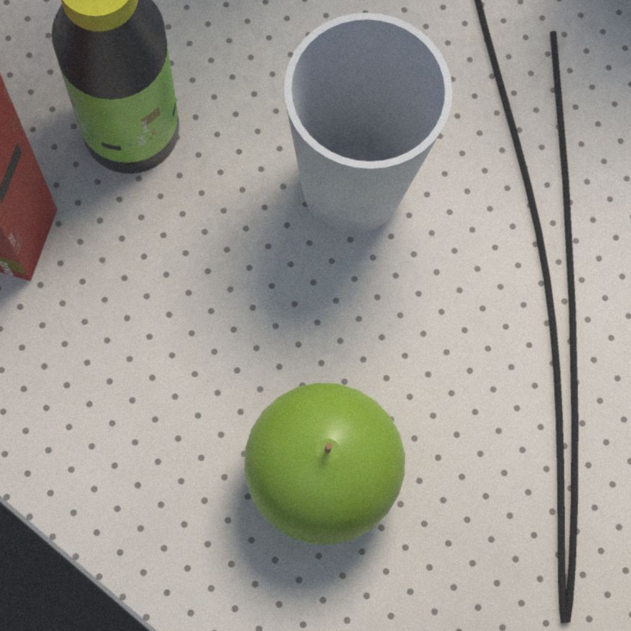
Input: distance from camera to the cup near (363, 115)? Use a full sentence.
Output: The cup near (363, 115) sits 66.6 cm from the camera.
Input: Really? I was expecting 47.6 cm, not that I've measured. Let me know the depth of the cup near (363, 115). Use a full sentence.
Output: The distance from the camera to the cup near (363, 115) is 66.6 cm.
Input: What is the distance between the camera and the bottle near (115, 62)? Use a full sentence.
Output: The range from the camera to the bottle near (115, 62) is 57.9 cm.
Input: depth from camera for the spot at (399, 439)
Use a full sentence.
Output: The camera sees the spot at (399, 439) at a depth of 61.3 cm.
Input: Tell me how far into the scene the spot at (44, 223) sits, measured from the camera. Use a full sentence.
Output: The spot at (44, 223) is at a depth of 66.3 cm.
